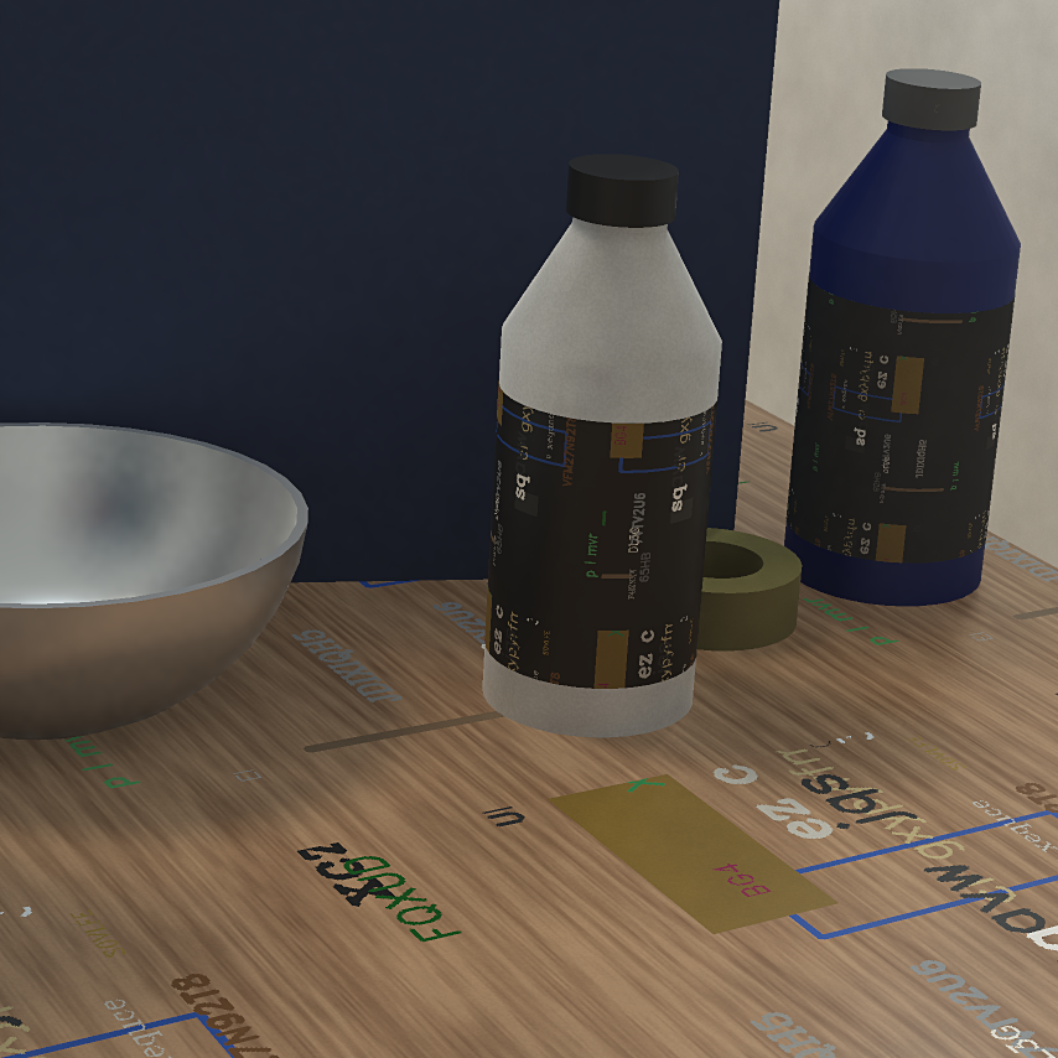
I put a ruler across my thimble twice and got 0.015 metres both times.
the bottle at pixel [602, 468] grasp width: 0.06 metres
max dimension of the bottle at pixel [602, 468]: 0.16 metres
